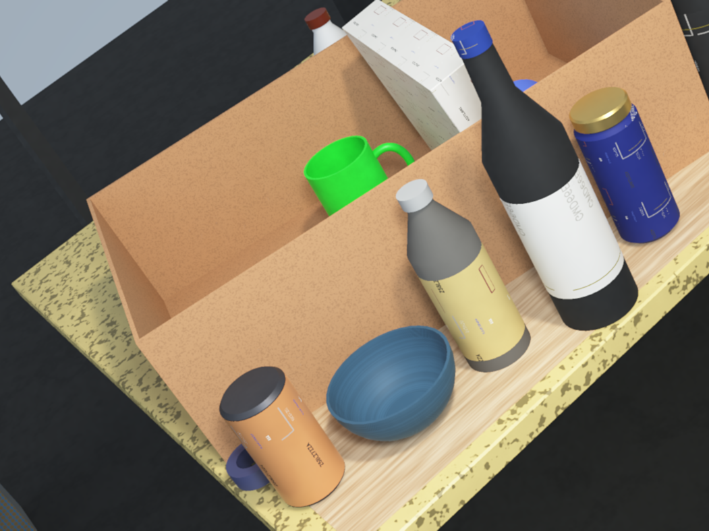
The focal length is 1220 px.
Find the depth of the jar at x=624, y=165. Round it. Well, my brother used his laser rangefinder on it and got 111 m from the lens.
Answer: Roughly 111 centimeters. The 111 m figure must have the wrong number or unit.
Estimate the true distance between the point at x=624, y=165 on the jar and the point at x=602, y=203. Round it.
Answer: around 11 centimeters
